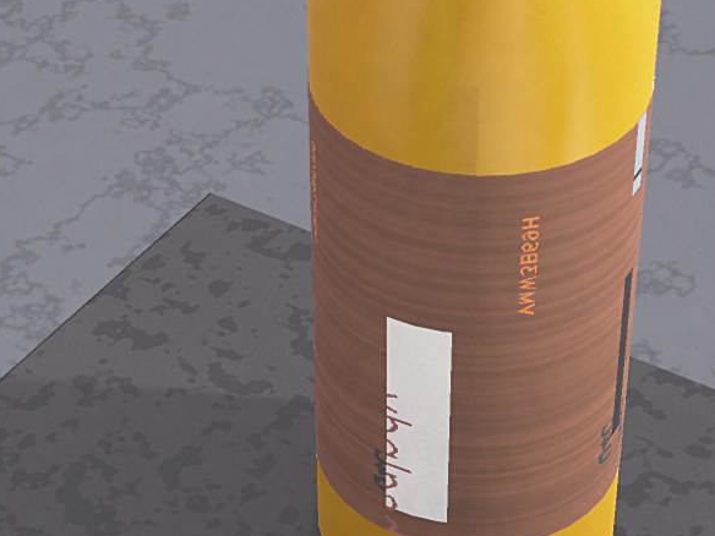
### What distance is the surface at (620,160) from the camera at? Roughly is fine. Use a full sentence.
The surface at (620,160) has a depth from the camera of 28 cm.

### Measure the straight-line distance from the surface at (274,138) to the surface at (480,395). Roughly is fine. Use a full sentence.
Measured in 3D, the distance from the surface at (274,138) to the surface at (480,395) is 161 cm.

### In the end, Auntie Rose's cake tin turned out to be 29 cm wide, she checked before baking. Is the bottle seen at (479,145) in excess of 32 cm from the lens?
Nope.

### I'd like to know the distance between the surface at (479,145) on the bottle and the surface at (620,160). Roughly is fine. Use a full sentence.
In the real scene, the surface at (479,145) on the bottle and the surface at (620,160) are separated by 2 cm, point to point.

